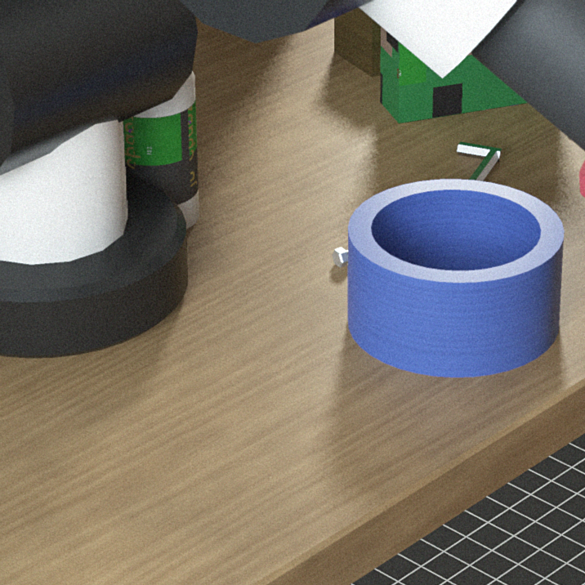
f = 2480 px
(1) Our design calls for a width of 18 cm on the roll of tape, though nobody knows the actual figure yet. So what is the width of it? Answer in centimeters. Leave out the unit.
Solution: 9.4
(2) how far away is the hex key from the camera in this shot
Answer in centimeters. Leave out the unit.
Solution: 126.9
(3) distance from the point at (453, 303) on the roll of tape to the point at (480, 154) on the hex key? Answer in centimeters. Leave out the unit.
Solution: 21.4
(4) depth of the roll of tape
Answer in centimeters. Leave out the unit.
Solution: 107
